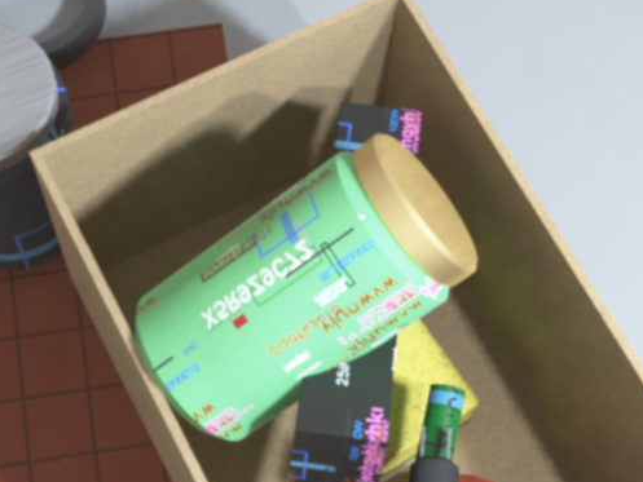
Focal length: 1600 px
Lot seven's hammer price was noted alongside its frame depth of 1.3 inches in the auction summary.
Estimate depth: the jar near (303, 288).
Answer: Relative to the camera, the jar near (303, 288) sits at a depth of 26.6 inches.
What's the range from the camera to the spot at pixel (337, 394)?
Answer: The spot at pixel (337, 394) has a depth from the camera of 27.3 inches.
